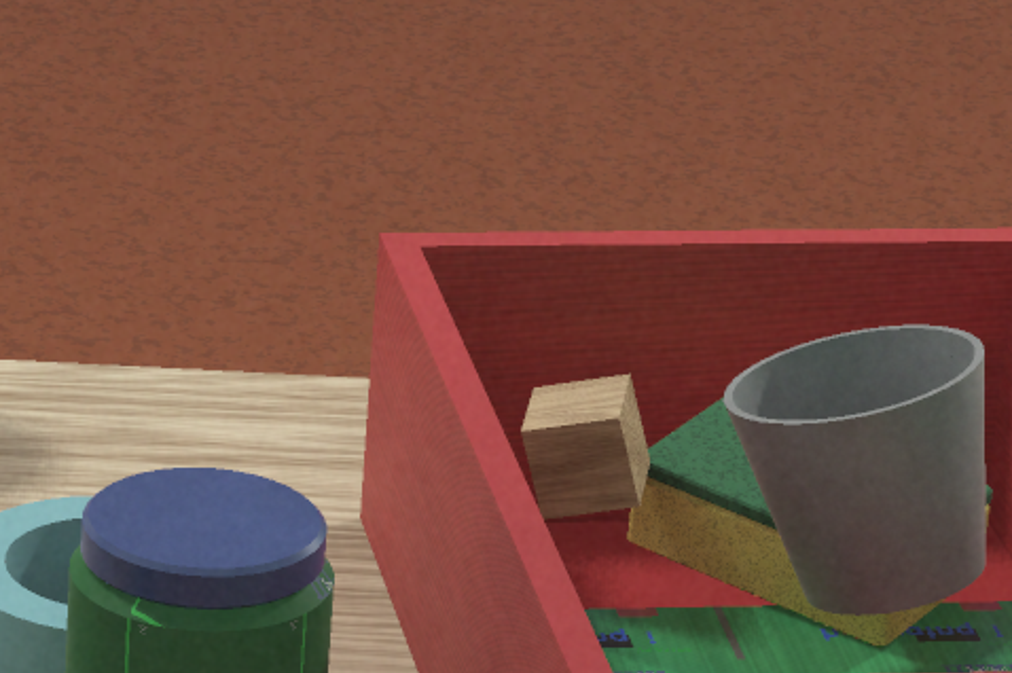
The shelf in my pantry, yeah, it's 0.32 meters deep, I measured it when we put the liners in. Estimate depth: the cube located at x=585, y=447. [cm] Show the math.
Physical size ≈ 4.1 cm
Endpoints: (529, 455), (644, 438)
Apparent size = √((644 - 529)² + (455 - 438)²) = 116 px
Focal length ≈ 4910 px
Depth = focal length × physical size / apparent size = 4910 × 4.1 / 116 = 173.5 cm
